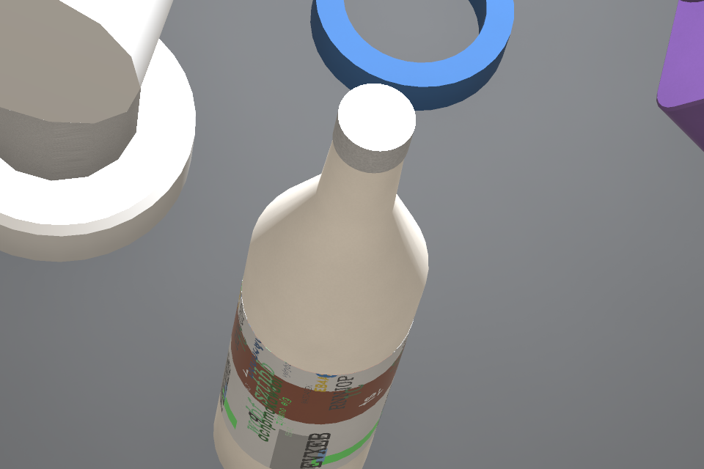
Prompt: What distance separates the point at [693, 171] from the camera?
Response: 132.9 centimeters

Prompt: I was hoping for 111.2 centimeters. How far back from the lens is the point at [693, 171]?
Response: 132.9 centimeters

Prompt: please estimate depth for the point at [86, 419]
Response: 121.8 centimeters

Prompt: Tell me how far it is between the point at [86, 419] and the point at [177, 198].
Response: 12.8 centimeters

